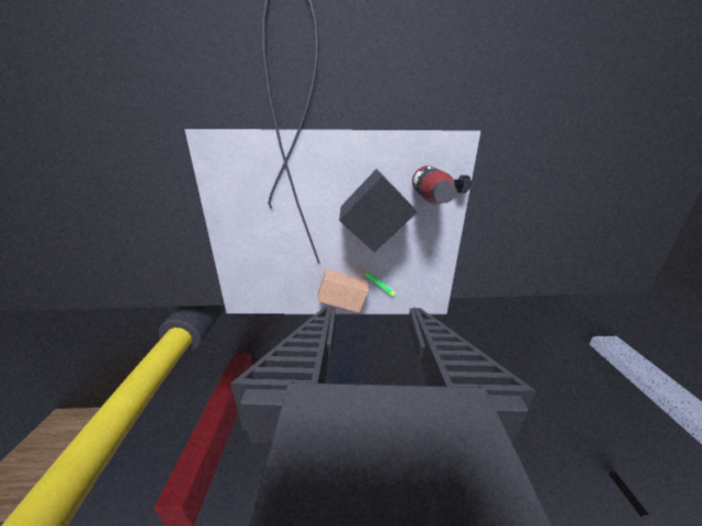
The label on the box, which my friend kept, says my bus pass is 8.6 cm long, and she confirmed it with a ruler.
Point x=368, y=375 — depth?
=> 192.5 cm
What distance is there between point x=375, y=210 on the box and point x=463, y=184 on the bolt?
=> 16.4 cm
